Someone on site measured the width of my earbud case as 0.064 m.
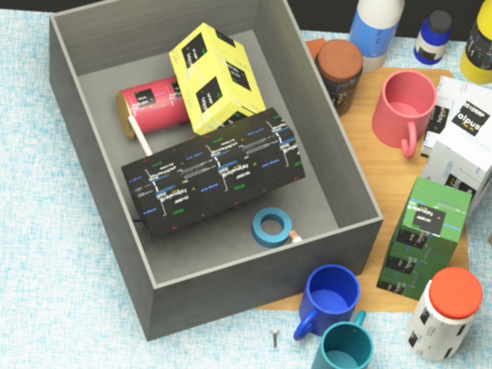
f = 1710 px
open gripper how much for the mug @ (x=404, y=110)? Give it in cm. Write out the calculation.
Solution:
Distance from the camera ≈ 229.3 cm
Opposite edges: (378, 101), (427, 121)
Size in pixels = √((427 - 378)² + (121 - 101)²) = 53 px
True size = distance from the camera × size in pixels / focal length = 229.3 × 53 / 1710 = 7.1 cm
